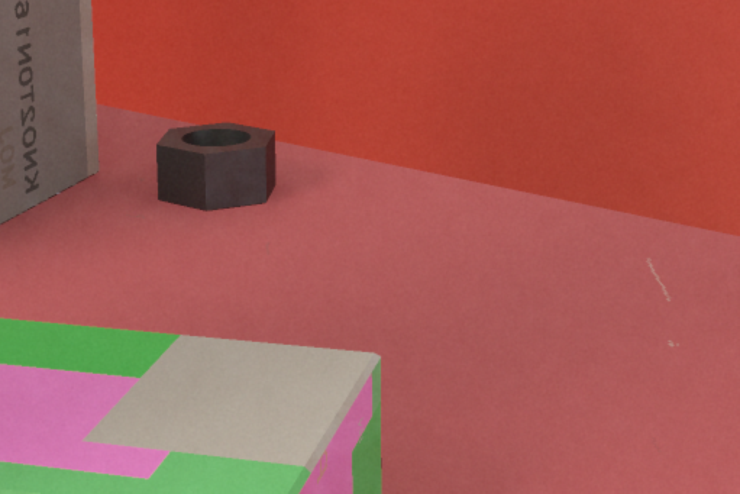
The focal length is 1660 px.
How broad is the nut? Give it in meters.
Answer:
0.027 m
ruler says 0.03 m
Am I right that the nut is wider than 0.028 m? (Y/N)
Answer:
Y
